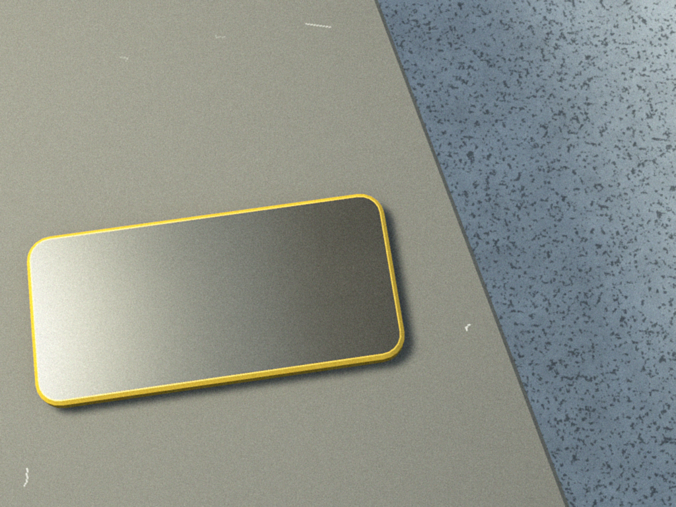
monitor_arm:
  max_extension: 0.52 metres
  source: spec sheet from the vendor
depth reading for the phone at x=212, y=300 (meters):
0.525
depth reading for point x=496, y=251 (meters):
1.18
